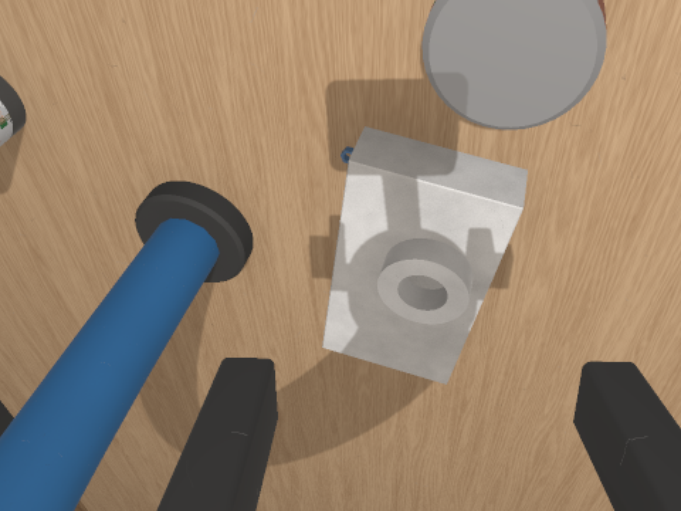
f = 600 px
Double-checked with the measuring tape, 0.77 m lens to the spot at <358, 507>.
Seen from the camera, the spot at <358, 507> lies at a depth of 0.77 m.
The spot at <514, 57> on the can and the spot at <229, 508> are 0.252 m apart.
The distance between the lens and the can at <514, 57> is 0.278 m.
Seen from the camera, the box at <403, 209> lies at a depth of 0.356 m.
